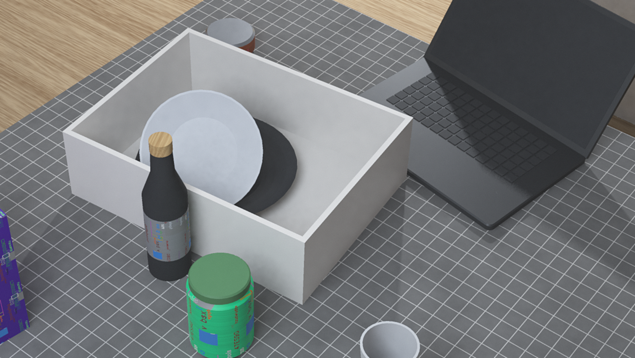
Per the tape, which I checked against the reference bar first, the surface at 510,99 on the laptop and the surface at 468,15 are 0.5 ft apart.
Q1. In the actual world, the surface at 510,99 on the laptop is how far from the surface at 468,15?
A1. 0.5 ft.

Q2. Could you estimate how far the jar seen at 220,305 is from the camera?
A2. Approximately 4.4 ft.

